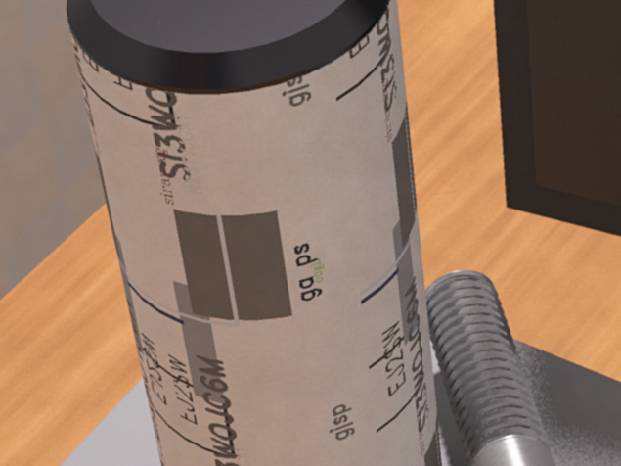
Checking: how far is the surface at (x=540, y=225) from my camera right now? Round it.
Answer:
approx. 76 centimeters
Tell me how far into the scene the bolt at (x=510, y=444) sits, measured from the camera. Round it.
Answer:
approx. 45 centimeters
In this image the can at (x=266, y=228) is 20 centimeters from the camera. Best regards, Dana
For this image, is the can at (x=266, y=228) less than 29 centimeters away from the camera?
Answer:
yes
